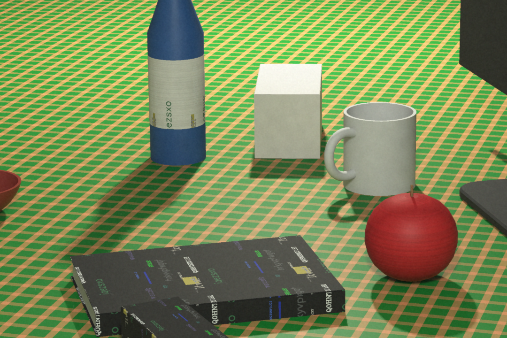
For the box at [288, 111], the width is 7 centimeters.
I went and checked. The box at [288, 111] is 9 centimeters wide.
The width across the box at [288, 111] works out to 9 centimeters.
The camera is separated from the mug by 232 centimeters.
